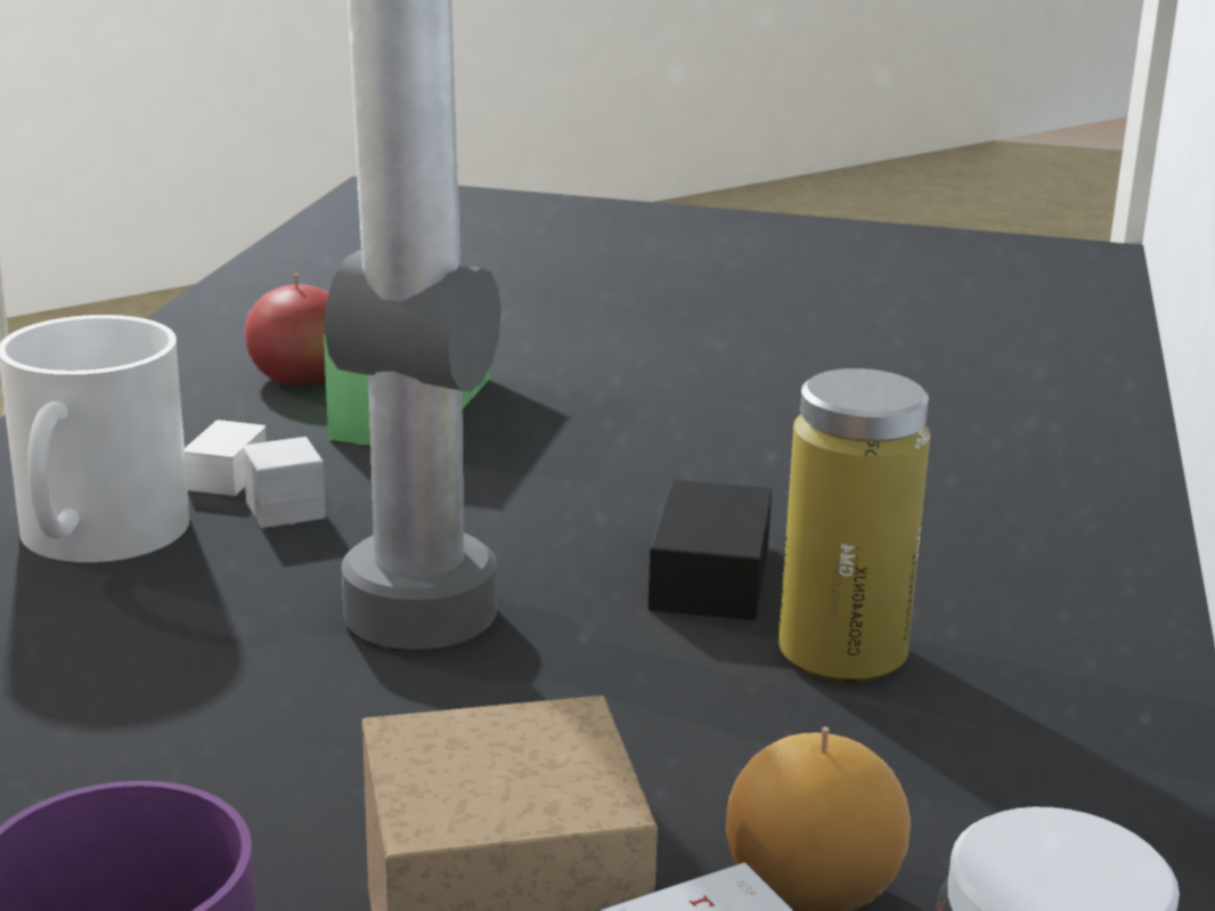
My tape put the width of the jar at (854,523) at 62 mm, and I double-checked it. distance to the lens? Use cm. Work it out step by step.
Physical size = 6.2 cm (given)
Opposite edges: (788, 521), (920, 530)
Size in pixels = √((920 − 788)² + (530 − 521)²) = 132 px
Focal length ≈ 1790 px
Depth = focal length × physical size / size in pixels = 1790 × 6.2 / 132 = 84.1 cm
